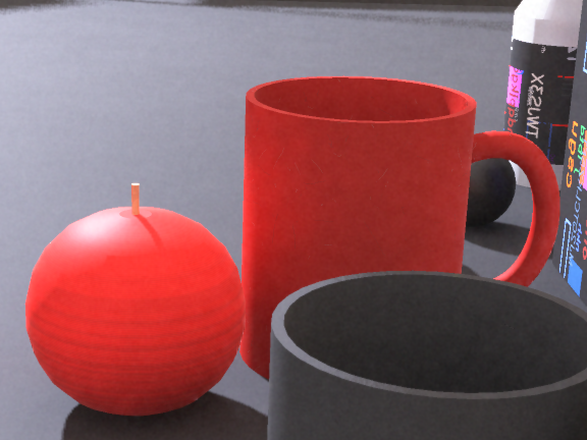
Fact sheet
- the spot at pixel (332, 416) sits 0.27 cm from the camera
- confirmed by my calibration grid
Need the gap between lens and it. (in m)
Roughly 0.27 m. The 0.27 cm figure must have the wrong number or unit.

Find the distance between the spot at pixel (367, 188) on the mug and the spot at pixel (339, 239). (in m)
0.02 m

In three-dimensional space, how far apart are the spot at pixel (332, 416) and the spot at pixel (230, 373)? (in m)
0.188 m

